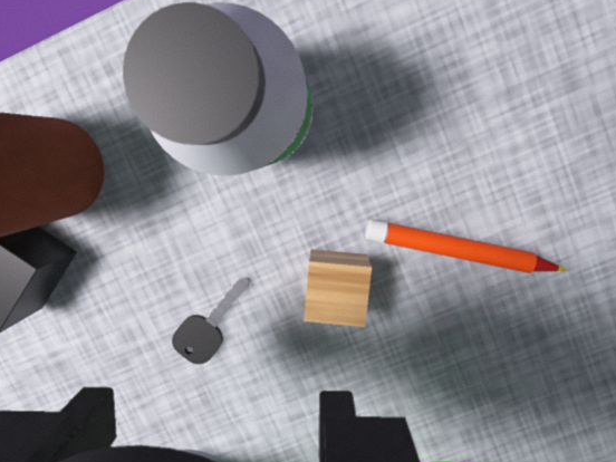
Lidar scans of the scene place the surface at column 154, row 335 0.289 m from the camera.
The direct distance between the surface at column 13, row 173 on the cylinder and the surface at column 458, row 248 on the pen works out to 0.206 m.
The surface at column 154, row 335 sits 0.289 m from the camera.
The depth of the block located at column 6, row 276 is 0.243 m.
